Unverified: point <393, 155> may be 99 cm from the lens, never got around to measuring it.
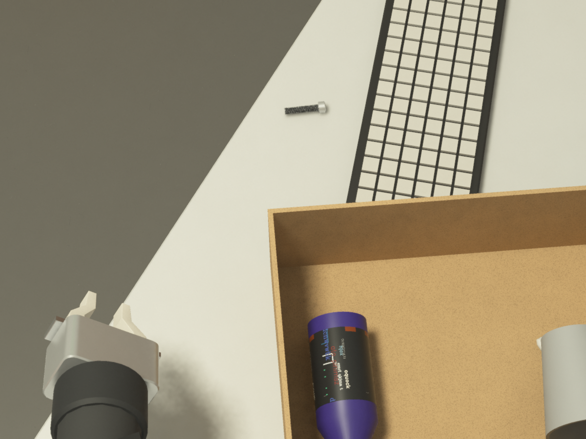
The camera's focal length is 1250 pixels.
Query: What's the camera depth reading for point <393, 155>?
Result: 127.5 cm
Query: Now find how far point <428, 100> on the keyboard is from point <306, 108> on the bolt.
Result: 12.8 cm
